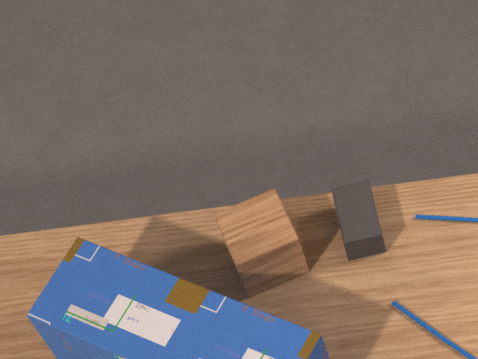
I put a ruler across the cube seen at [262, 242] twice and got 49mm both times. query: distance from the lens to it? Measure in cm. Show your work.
True size = 4.9 cm (from the question)
Edges: (230, 256), (293, 229)
Apparent size = √((293 − 230)² + (256 − 229)²) = 69 px
Focal length ≈ 1480 px
Depth = focal length × true size ÷ apparent size = 1480 × 4.9 ÷ 69 = 105.1 cm
